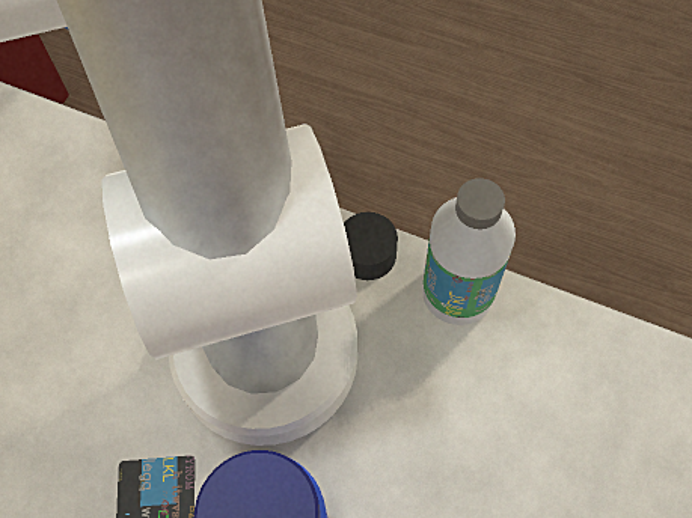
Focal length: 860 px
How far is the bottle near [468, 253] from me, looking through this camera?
559 millimeters.

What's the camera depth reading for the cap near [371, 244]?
655 millimeters.

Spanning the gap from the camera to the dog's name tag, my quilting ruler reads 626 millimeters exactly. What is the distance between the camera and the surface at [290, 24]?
1624 millimeters.

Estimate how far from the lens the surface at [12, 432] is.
627 millimeters.

